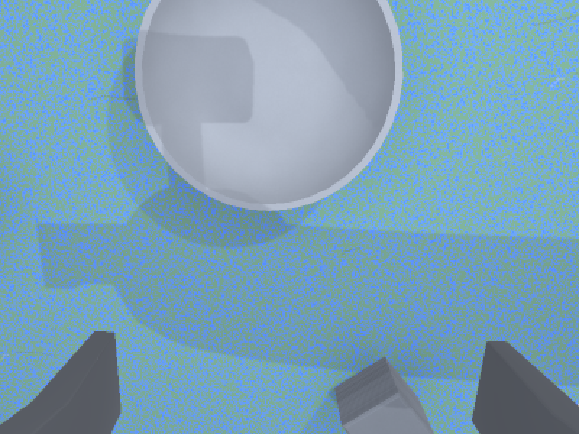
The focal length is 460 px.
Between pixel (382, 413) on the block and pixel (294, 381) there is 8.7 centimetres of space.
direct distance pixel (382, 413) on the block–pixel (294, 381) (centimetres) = 8.7
